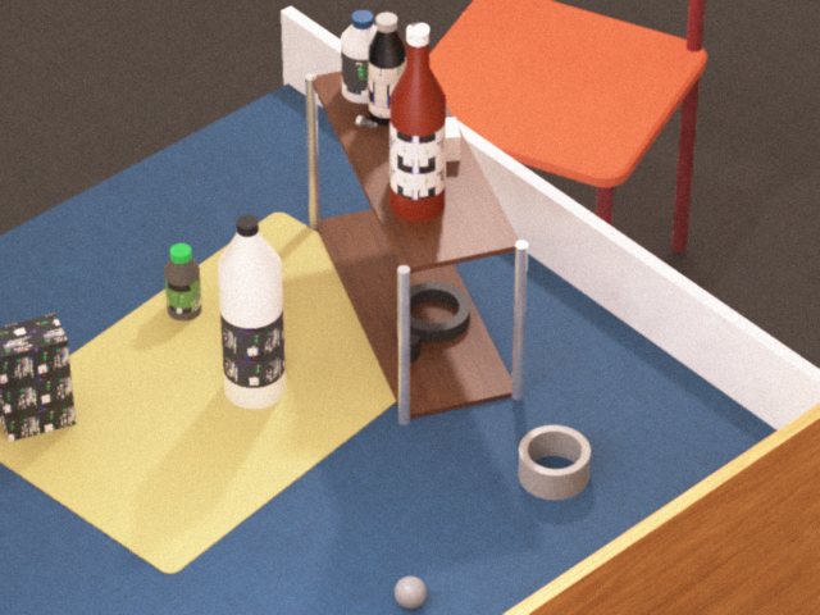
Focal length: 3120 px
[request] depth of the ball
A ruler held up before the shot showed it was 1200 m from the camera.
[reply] Roughly 4.12 m. The 1200 m figure must have the wrong number or unit.
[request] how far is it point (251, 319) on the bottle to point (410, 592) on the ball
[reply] About 0.47 m.
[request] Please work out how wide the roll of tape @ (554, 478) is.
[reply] About 0.1 m.
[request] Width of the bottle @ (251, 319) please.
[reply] About 0.09 m.
